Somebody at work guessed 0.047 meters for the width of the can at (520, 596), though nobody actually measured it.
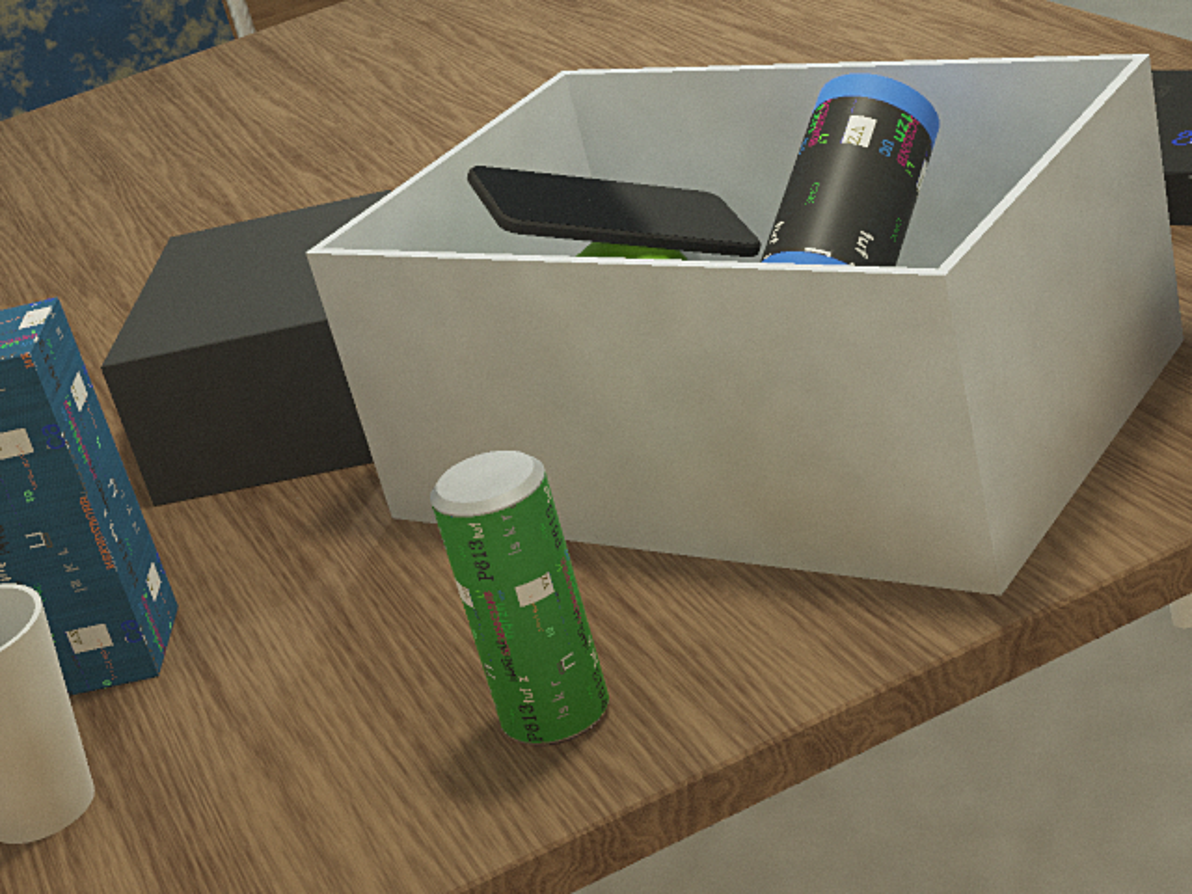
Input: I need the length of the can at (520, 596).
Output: It's 0.14 meters long.
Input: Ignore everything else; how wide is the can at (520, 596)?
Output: Around 0.051 meters, I'd say.
